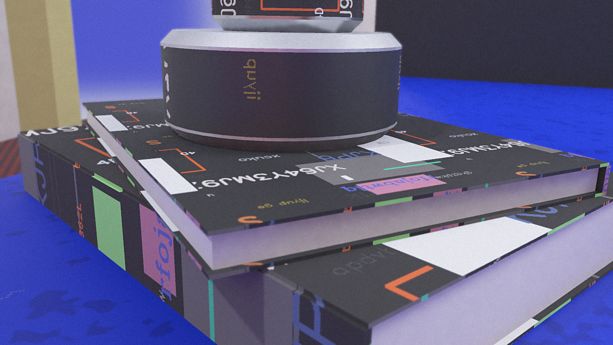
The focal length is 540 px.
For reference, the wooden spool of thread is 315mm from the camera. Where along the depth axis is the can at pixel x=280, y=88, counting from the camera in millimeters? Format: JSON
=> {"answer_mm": 158}
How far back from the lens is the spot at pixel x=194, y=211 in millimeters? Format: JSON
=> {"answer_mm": 114}
